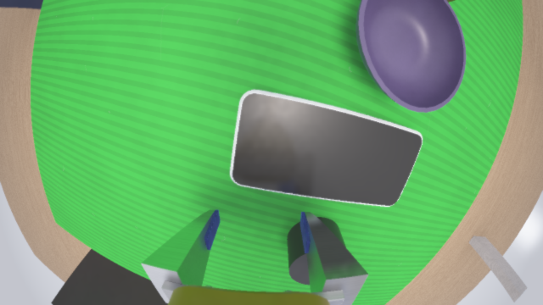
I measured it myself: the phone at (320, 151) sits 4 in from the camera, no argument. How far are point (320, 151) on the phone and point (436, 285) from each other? about 82.8 in
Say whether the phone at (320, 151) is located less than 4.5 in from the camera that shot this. yes
